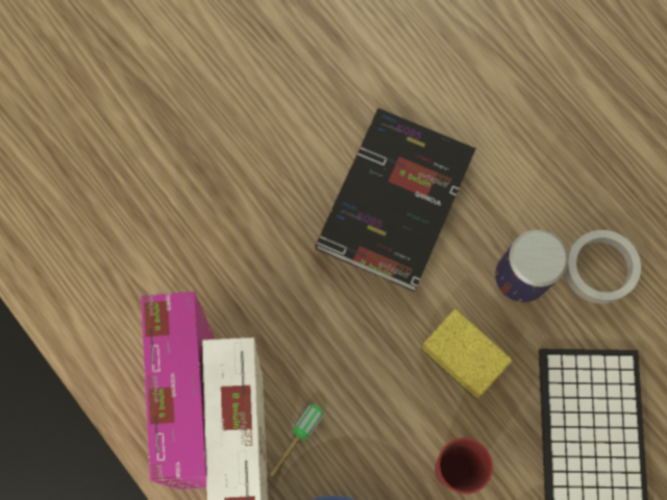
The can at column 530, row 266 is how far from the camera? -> 1355mm.
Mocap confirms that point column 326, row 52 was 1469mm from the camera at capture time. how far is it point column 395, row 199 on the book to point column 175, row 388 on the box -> 452mm.
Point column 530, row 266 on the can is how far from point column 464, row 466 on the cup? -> 263mm.
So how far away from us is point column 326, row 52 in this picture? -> 1469mm.
